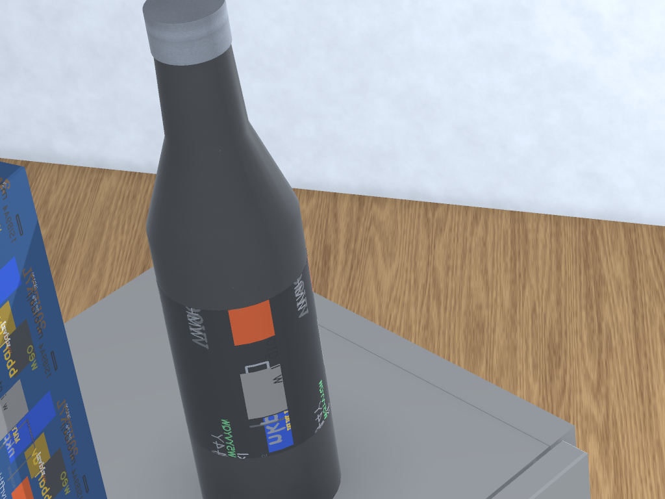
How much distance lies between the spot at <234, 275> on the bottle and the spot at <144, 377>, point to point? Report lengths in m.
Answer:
It's about 0.182 m.
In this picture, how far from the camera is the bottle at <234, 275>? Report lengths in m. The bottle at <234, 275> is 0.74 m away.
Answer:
It's 0.74 m, as stated.
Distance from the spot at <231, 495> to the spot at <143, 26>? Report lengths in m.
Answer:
Straight line: 3.063 m.
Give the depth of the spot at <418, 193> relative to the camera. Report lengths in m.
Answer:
The camera is 3.816 m from the spot at <418, 193>.
